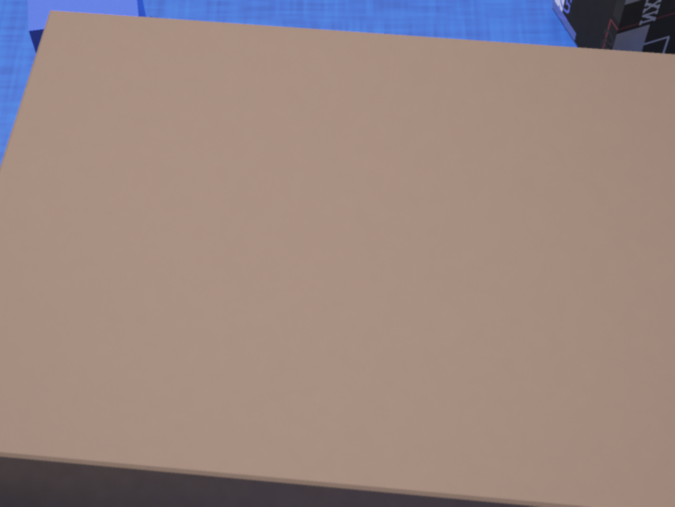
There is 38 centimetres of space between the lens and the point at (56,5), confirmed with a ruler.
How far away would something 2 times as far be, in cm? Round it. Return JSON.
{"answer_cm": 76}
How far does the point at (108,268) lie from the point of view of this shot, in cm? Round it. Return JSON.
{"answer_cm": 31}
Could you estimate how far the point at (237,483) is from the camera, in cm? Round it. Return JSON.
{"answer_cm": 28}
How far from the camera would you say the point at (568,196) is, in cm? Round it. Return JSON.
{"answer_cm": 32}
